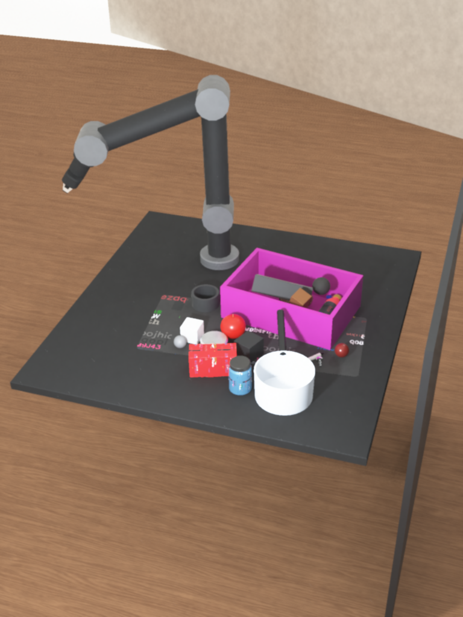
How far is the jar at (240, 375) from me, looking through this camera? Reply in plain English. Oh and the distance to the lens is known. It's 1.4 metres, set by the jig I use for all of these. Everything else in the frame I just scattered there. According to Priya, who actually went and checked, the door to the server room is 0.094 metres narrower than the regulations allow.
The distance between the lens and the jar at (240, 375) is 1.4 metres.

